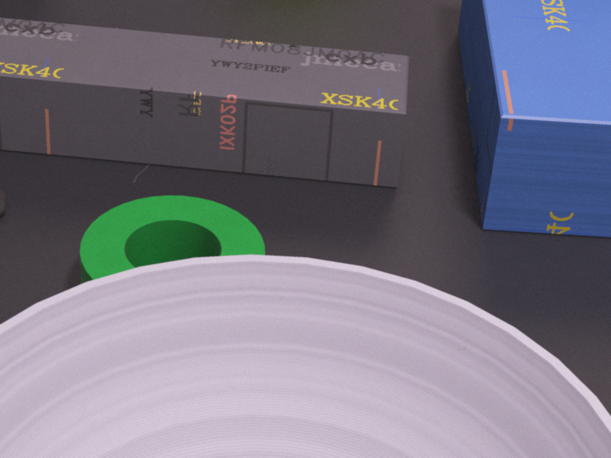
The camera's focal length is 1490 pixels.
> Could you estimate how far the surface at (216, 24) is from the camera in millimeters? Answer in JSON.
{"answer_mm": 656}
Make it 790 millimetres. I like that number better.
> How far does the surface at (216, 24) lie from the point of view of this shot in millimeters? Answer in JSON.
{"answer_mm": 656}
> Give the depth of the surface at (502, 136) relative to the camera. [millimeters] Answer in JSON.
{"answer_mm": 519}
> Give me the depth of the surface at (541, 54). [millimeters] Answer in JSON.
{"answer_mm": 551}
